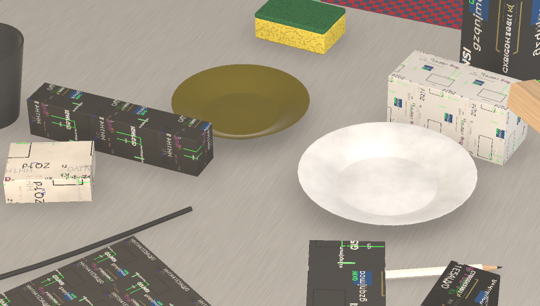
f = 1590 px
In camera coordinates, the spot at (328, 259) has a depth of 4.5 feet.
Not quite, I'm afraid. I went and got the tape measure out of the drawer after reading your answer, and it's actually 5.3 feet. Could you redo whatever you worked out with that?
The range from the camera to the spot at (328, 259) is 5.3 feet.
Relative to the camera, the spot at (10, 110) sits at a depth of 6.6 feet.
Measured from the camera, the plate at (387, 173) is 6.3 feet away.
